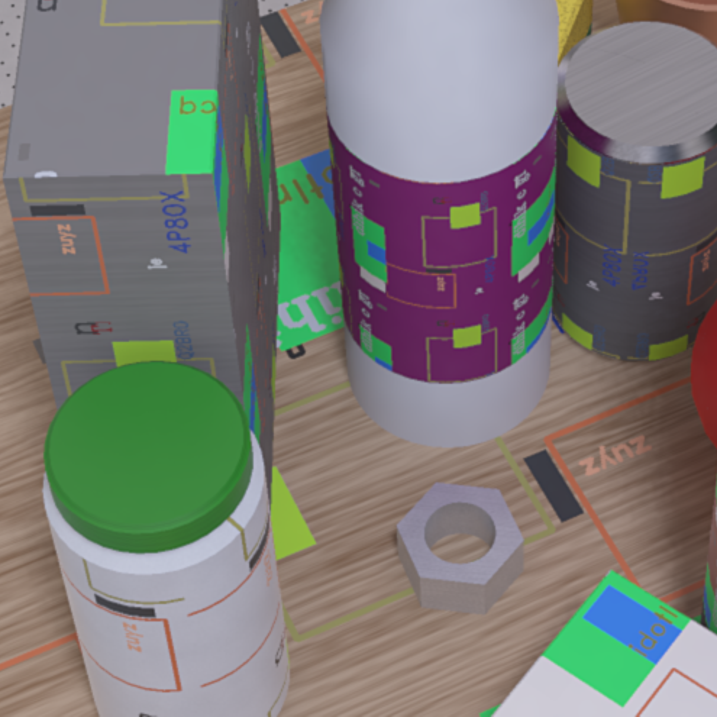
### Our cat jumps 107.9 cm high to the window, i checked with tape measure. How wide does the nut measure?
Looks like 4.4 cm.

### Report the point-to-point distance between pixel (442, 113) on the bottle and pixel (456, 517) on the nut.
I get 17.6 cm.

